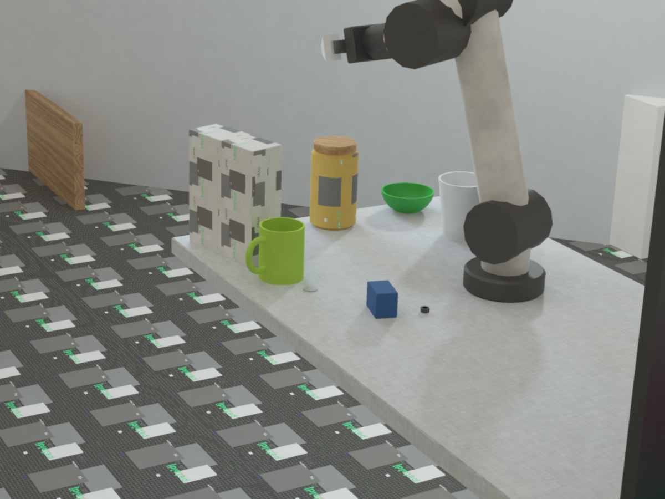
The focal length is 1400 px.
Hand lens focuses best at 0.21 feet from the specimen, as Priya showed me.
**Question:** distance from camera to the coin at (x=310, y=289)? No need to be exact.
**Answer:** Approximately 7 feet.

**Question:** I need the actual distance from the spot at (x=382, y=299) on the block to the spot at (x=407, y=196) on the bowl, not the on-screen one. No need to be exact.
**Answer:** 2 feet

